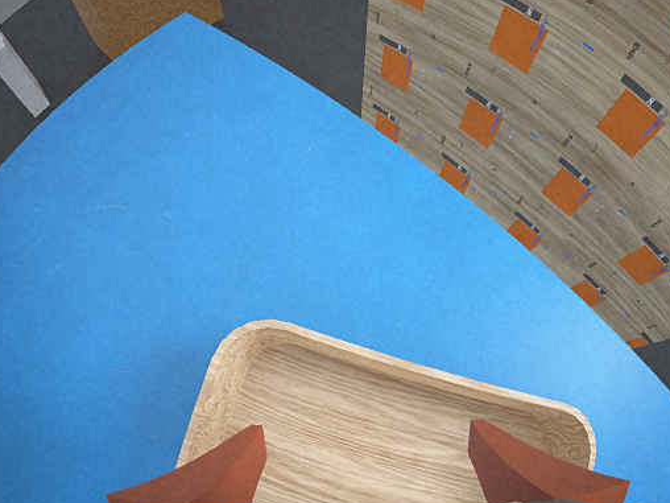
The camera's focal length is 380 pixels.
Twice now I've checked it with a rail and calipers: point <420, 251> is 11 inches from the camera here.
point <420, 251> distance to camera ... 11 inches.
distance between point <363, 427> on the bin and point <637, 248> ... 28 inches.
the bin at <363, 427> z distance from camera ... 9 inches.
